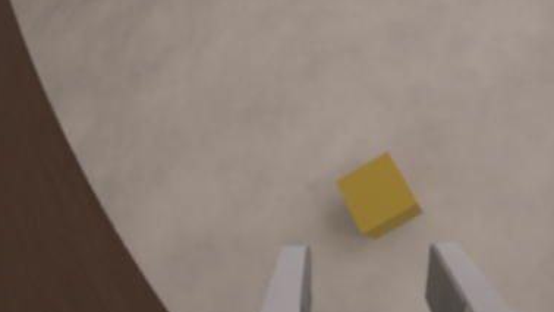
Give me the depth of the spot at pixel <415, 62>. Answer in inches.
10.4
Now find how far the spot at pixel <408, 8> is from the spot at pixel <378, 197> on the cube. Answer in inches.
5.8
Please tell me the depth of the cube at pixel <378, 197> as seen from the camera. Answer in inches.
8.5
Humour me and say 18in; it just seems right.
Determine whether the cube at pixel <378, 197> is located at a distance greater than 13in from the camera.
no
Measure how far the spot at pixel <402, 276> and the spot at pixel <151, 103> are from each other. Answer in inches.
9.9
